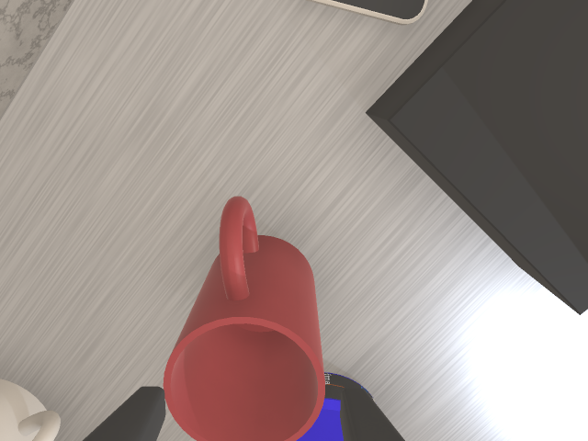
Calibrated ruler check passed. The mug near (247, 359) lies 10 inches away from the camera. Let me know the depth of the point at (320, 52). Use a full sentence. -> Along the camera's viewing axis, the point at (320, 52) is 9.5 inches out.
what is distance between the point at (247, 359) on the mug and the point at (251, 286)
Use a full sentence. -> Measured in 3D, the distance from the point at (247, 359) on the mug to the point at (251, 286) is 2.9 inches.
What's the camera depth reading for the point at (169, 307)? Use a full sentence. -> Seen from the camera, the point at (169, 307) lies at a depth of 11.2 inches.
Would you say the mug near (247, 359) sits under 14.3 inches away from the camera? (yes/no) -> yes
